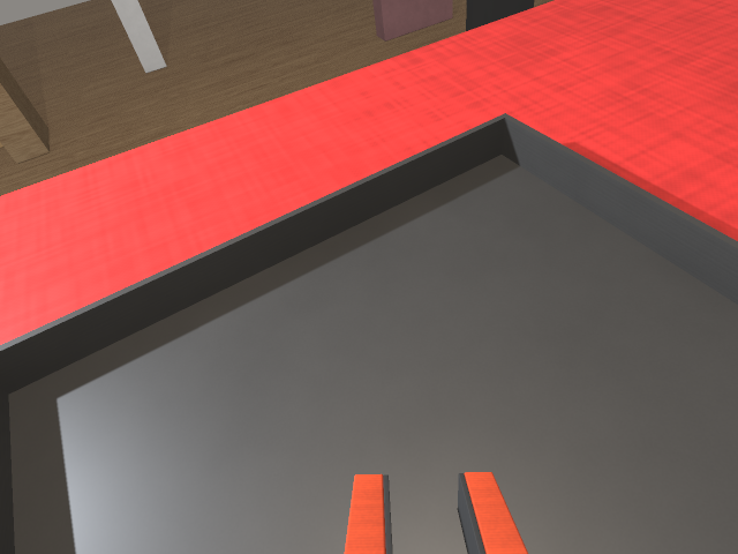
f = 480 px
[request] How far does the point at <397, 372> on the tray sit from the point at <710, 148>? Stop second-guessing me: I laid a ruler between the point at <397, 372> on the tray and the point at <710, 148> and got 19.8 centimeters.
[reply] 19.8 centimeters
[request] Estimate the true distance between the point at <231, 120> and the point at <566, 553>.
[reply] 30.1 centimeters
